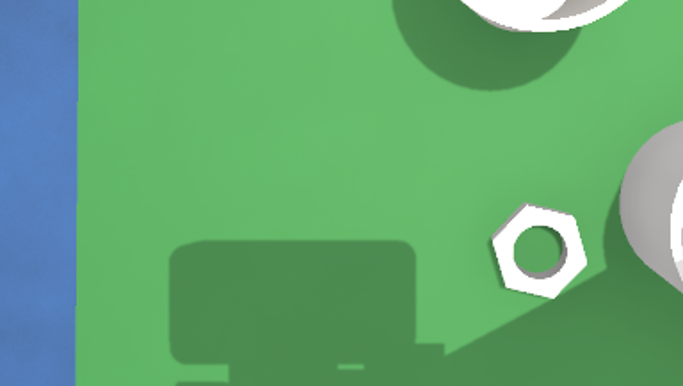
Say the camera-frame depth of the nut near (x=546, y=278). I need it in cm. about 36.5 cm
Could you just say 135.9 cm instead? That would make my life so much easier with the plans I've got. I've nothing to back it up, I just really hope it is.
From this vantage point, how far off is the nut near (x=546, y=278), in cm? about 36.5 cm
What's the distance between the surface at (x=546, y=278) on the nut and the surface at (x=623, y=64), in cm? about 8.8 cm
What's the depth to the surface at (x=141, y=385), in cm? about 40.5 cm
